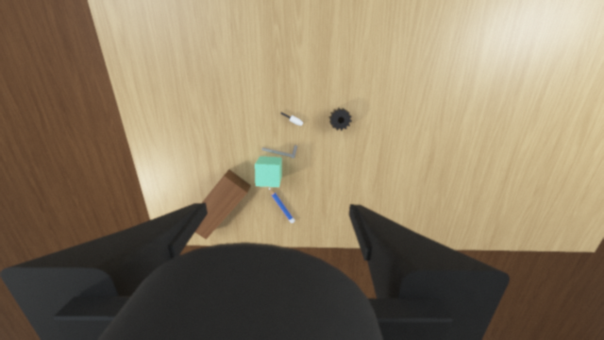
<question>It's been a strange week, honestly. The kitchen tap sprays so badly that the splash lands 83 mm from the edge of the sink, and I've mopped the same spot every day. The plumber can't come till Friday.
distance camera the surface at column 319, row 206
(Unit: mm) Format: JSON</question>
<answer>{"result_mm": 438}</answer>
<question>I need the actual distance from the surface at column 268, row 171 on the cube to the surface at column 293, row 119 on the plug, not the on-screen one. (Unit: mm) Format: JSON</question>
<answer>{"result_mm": 92}</answer>
